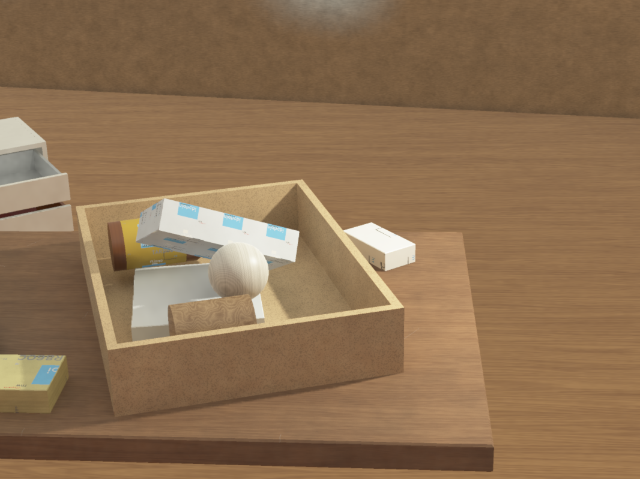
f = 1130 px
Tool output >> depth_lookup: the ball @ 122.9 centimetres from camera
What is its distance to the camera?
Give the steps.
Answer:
Distance from the camera = 122.9 cm (as stated)
Answer: 122.9 cm
